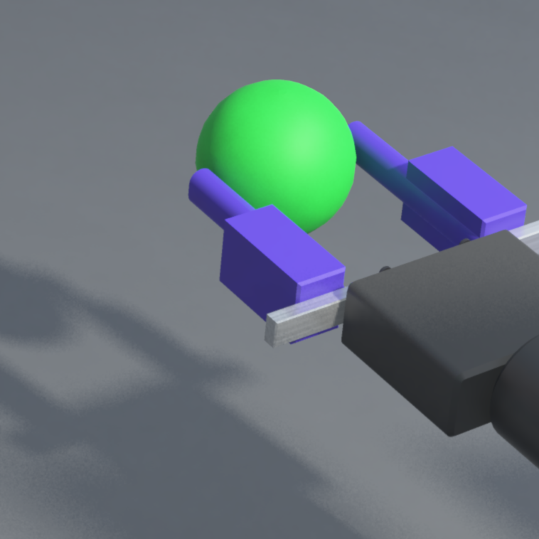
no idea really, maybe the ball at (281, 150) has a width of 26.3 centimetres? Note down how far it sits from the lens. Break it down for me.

Physical size: about 5.5 cm
Endpoints: (217, 105), (349, 191)
Apparent size = sqrt((349 - 217)^2 + (191 - 105)^2) = 158 px
Focal length: about 3250 px
Depth = focal length * physical size / apparent size = 3250 * 5.5 / 158 = 113.1 cm
